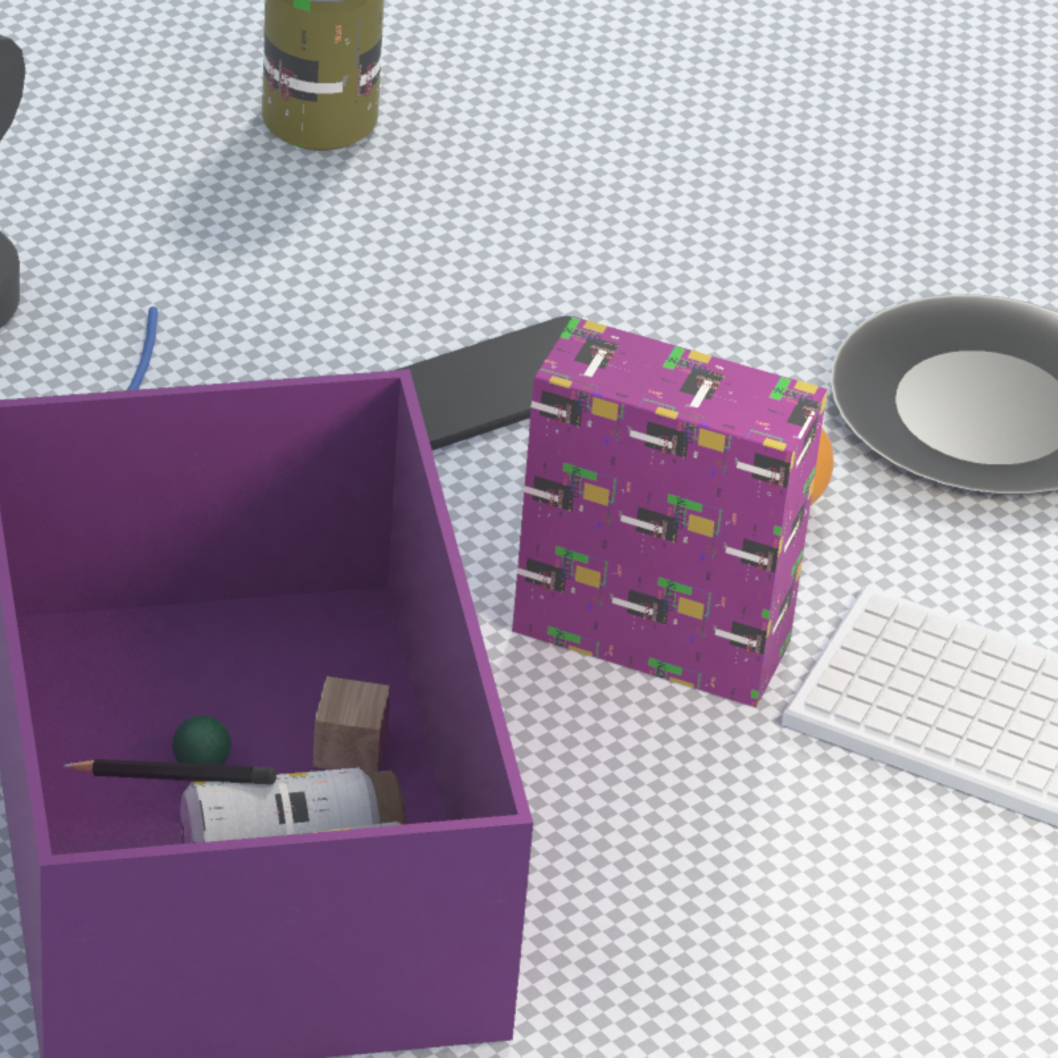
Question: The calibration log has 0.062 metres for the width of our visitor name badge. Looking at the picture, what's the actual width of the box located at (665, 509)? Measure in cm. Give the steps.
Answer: Depth ~ 245.4 cm
Endpoints: (526, 472), (803, 551)
Apparent size = sqrt((803 - 526)**2 + (551 - 472)**2) = 288 px
Focal length ~ 4160 px
Actual size = depth * apparent size / focal length = 245.4 * 288 / 4160 = 17.0 cm
